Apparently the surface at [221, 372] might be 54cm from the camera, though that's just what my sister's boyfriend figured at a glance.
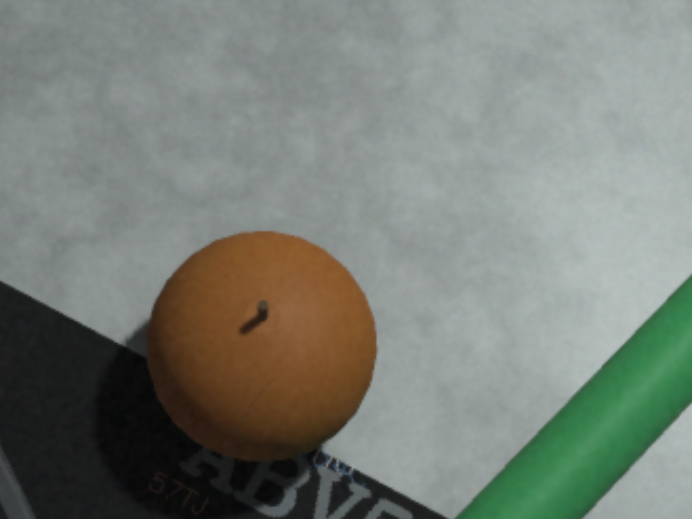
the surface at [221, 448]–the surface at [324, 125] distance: 12cm
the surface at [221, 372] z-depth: 39cm
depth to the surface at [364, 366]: 41cm
